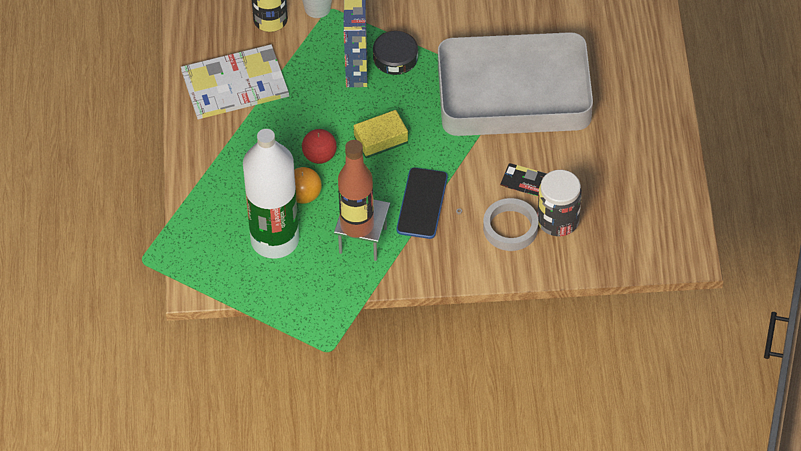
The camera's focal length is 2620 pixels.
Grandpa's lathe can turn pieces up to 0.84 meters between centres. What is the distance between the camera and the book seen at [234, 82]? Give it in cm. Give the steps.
True span ≈ 17.8 cm
Edges: (188, 93), (280, 70)
Apparent span = √((280 − 188)² + (93 − 70)²) = 95 px
Distance = focal length × true span / apparent span = 2620 × 17.8 / 95 = 490.9 cm
